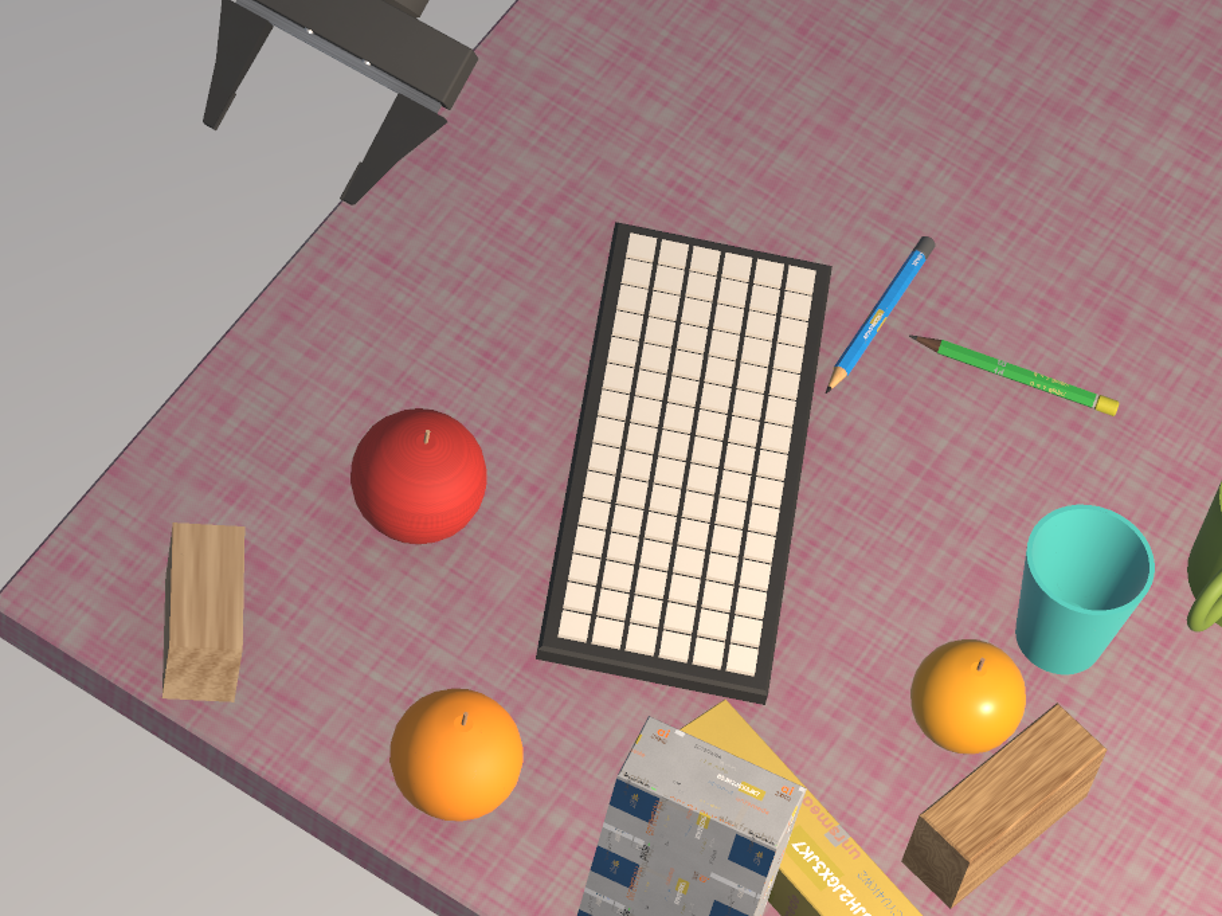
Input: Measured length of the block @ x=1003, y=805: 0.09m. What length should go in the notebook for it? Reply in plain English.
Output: 0.09m end to end.
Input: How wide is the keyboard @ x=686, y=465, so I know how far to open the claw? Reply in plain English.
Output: 0.1m wide.
